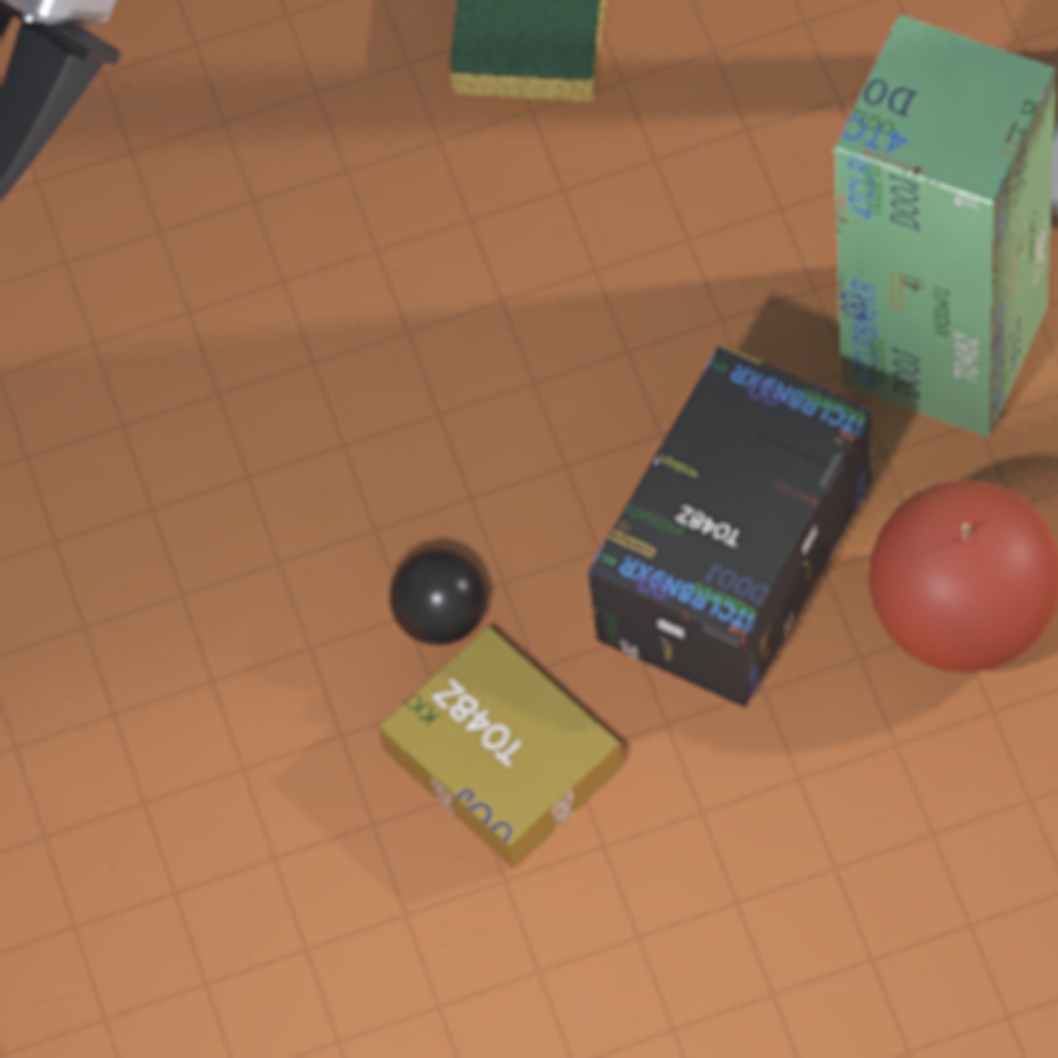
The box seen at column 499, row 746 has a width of 0.08 m.
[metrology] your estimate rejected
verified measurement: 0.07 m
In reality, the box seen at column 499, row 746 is 0.07 m wide.
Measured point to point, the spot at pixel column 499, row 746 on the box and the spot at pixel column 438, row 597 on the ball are 0.06 m apart.
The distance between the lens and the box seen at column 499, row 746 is 1.95 m.
